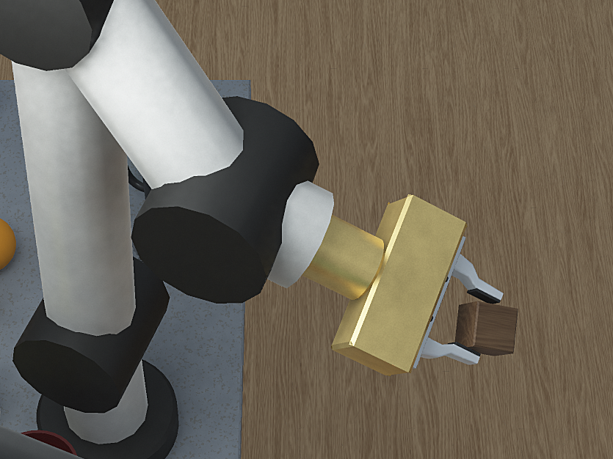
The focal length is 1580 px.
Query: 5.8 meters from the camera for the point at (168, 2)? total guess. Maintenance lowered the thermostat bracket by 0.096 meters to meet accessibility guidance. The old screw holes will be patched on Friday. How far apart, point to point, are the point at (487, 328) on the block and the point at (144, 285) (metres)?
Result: 0.363 meters
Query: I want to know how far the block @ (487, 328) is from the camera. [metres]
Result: 1.236 meters
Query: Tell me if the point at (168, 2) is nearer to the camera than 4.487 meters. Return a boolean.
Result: true
